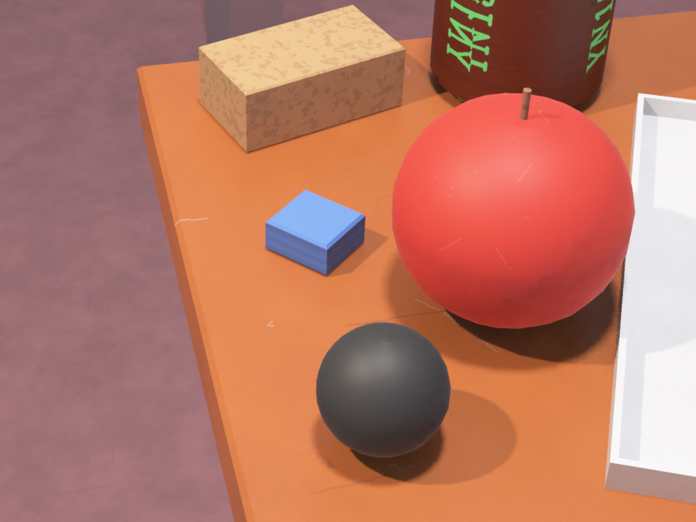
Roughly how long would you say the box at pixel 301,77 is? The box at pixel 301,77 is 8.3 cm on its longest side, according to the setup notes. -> 8.3 cm.
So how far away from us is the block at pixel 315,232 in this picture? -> 50.1 cm.
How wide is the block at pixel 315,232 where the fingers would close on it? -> 3 cm.
